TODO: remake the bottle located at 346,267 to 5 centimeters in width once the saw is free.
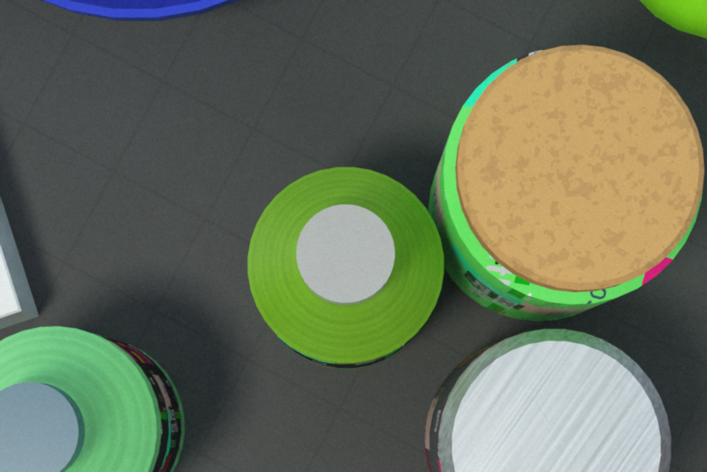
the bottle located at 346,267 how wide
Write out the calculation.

Distance ≈ 58.1 cm
Edge pixels: (270, 202), (420, 328)
Span in the image = √((420 − 270)² + (328 − 202)²) = 196 px
Focal length ≈ 1790 px
Actual span = distance × span in the image ÷ focal length = 58.1 × 196 ÷ 1790 = 6.4 cm
